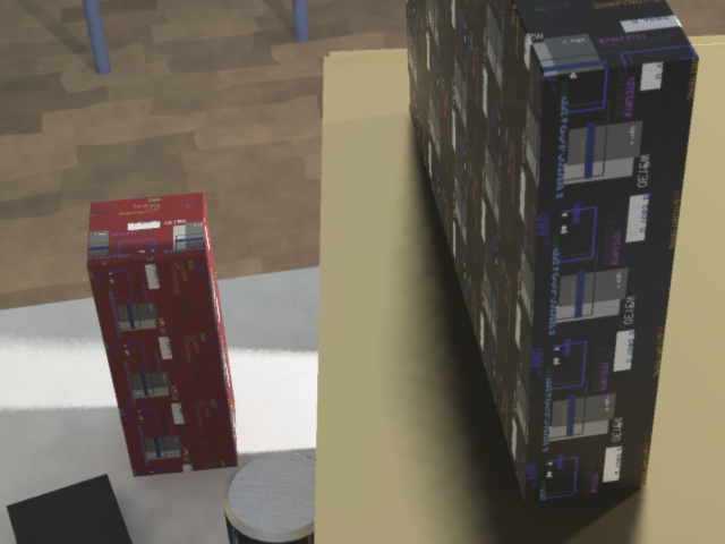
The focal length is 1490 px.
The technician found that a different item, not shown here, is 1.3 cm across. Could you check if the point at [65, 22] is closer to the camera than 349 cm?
Yes.
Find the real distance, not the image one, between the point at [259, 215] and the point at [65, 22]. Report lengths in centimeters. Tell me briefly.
About 74 cm.
